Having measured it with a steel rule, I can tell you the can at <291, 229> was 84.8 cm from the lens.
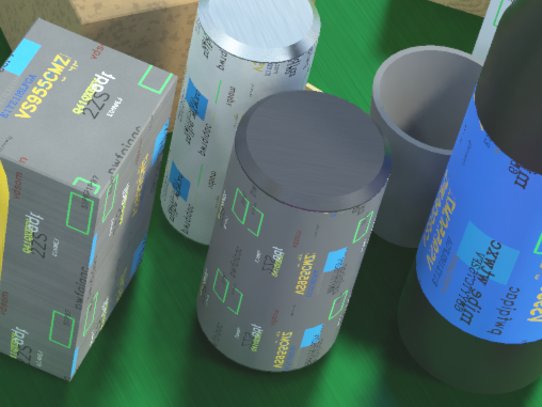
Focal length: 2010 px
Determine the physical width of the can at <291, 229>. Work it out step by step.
Depth = 84.8 cm (your figure)
Endpoints: (216, 212), (364, 249)
Apparent span = sqrt((364 - 216)**2 + (249 - 212)**2) = 153 px
True span = depth * apparent span / focal length = 84.8 * 153 / 2010 = 6.5 cm
